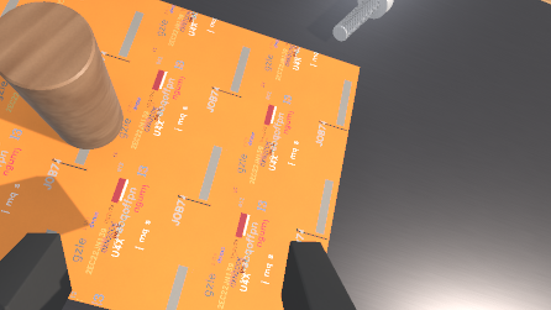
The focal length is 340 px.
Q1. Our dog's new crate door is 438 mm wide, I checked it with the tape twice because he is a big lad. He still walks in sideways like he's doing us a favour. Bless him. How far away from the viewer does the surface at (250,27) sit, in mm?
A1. Around 240 mm.

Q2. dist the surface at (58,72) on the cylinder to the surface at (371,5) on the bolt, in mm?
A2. Around 214 mm.

